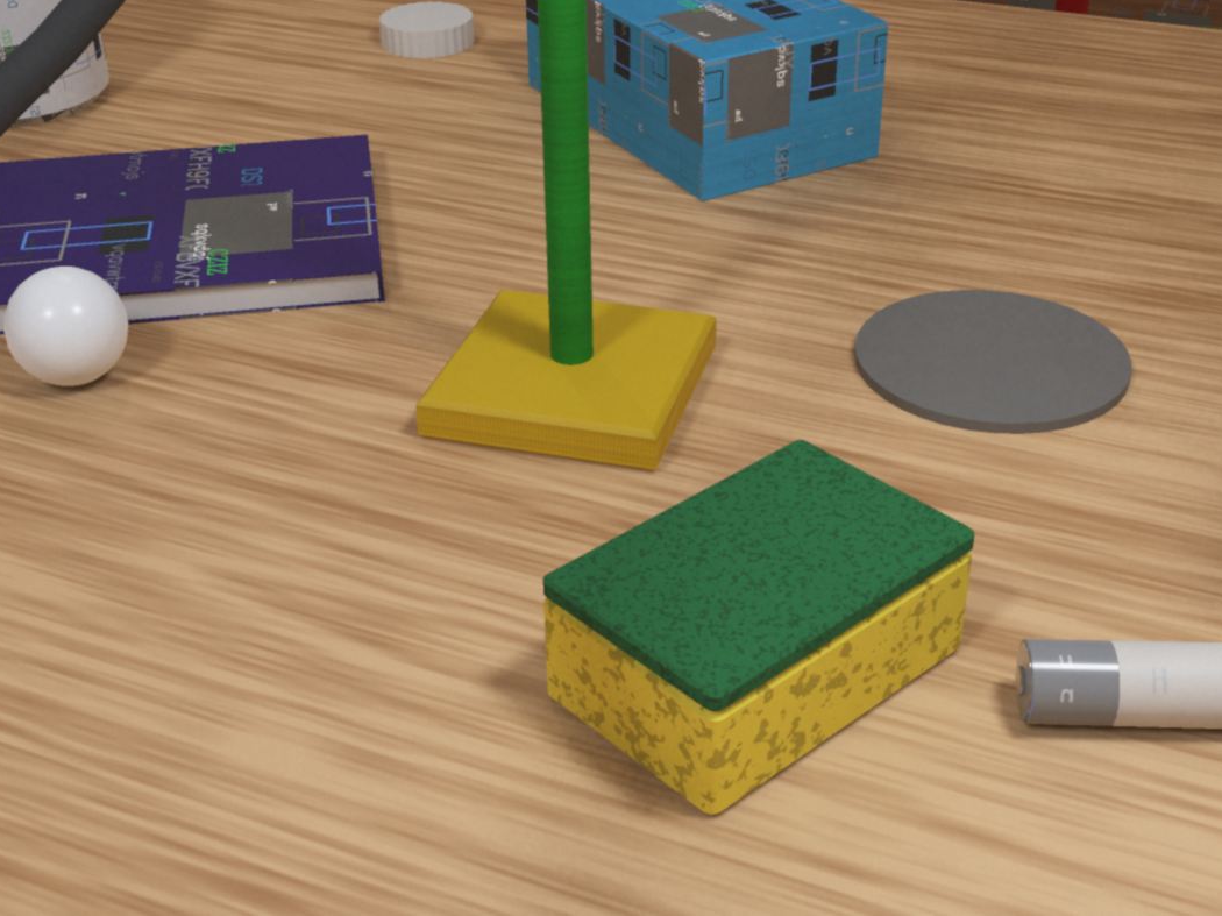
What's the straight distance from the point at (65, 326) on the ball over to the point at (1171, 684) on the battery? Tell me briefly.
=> Around 353 mm, point to point.
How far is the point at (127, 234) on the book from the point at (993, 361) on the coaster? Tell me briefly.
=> My estimate is 325 mm.
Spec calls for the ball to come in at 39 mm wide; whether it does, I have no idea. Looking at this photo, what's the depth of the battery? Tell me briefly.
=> Maybe 404 mm.
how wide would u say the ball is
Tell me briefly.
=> Maybe 38 mm.
